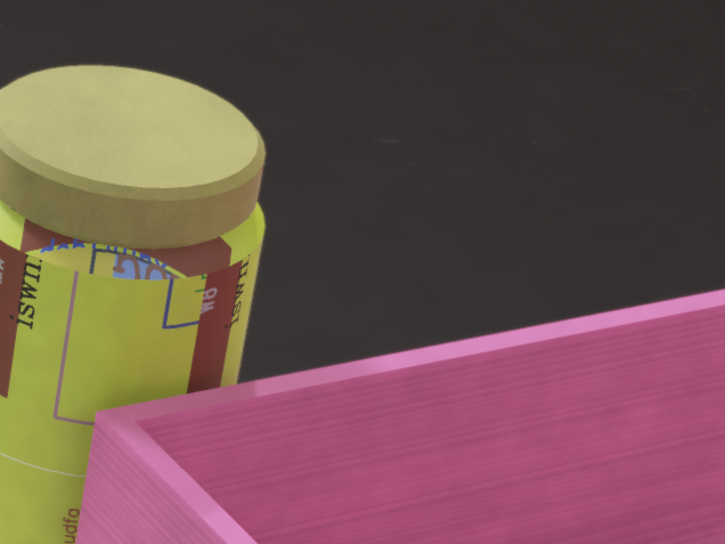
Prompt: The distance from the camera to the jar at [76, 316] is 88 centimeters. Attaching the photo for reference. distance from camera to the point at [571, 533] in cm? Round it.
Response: 101

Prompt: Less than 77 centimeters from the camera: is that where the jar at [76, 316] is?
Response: no

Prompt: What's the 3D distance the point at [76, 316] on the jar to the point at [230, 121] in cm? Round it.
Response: 7

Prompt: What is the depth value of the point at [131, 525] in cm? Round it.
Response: 87

